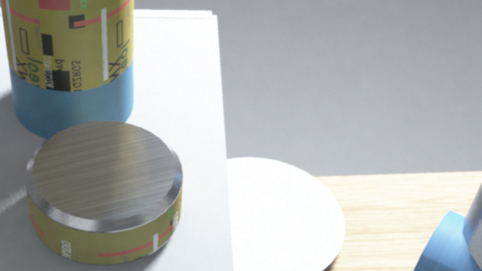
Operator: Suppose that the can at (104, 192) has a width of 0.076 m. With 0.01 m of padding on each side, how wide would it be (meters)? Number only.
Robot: 0.096
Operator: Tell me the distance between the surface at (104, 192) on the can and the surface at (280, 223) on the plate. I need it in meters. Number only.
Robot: 0.506
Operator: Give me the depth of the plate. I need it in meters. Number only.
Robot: 0.926
